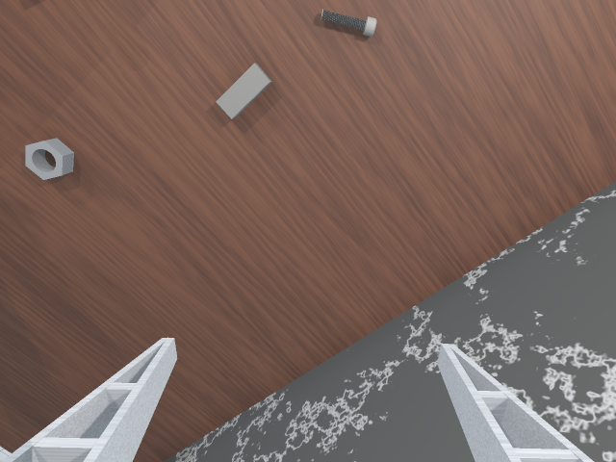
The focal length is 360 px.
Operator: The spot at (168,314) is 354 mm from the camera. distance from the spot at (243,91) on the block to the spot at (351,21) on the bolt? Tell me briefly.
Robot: I get 90 mm.
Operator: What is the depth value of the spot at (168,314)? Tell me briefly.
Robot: It's 354 mm, as stated.
